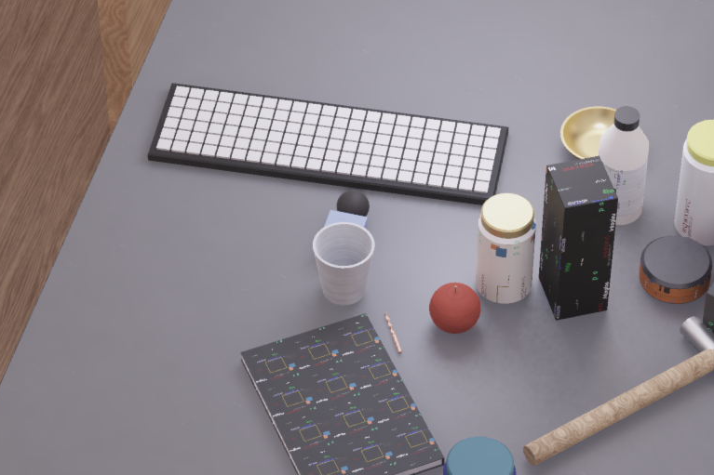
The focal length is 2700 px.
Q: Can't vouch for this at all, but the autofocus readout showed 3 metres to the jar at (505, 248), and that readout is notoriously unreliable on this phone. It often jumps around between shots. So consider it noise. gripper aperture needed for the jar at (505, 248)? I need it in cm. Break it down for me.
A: Depth ≈ 312.7 cm
Opposite edges: (477, 246), (533, 250)
Size in the image = √((533 - 477)² + (250 - 246)²) = 56 px
Actual size = depth · size in the image / focal length = 312.7 · 56 / 2700 = 6.5 cm
